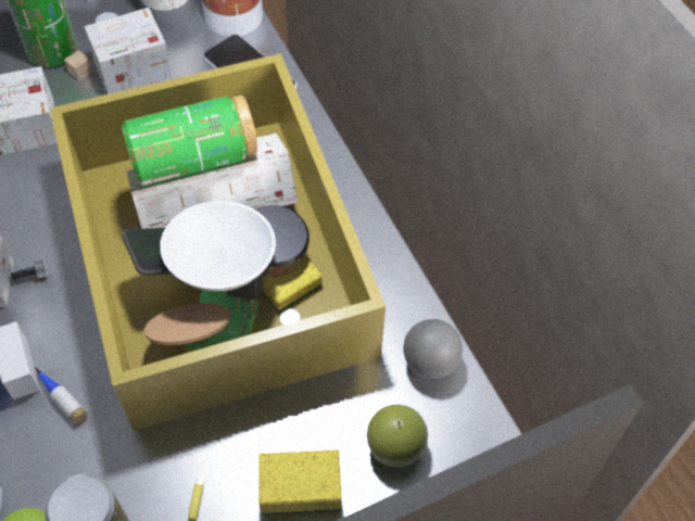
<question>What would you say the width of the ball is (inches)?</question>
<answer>approximately 2.6 inches</answer>
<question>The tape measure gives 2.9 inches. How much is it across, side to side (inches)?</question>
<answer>2.9 inches</answer>
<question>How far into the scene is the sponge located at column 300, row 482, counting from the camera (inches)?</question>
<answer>approximately 44.5 inches</answer>
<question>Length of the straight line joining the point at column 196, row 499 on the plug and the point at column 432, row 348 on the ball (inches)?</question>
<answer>approximately 13.4 inches</answer>
